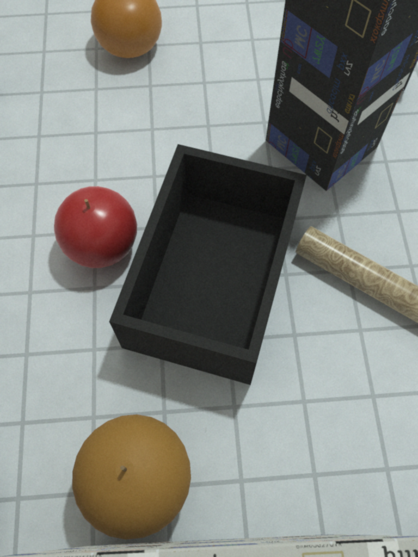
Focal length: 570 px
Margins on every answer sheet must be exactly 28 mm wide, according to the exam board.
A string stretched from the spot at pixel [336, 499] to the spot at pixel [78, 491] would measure 177 mm.
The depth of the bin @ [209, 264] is 466 mm.
